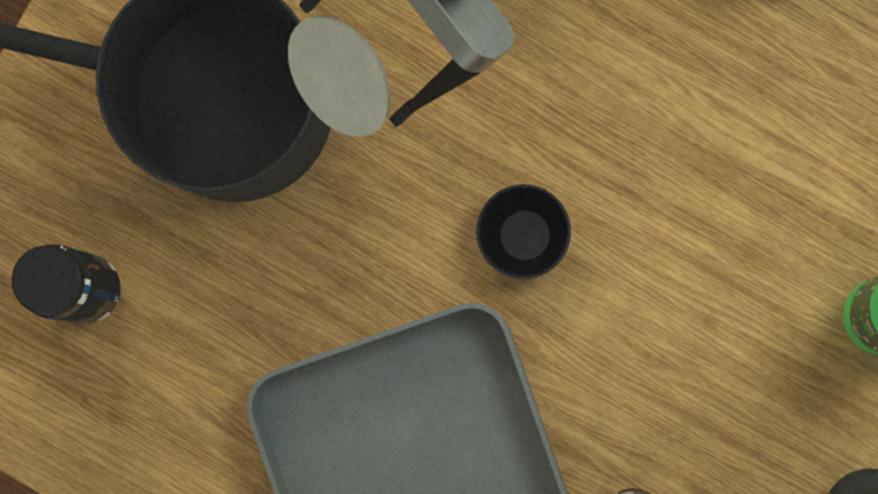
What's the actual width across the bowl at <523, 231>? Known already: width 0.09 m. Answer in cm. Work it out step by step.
Real size ~ 9.0 cm (as stated)
Answer: 9.0 cm
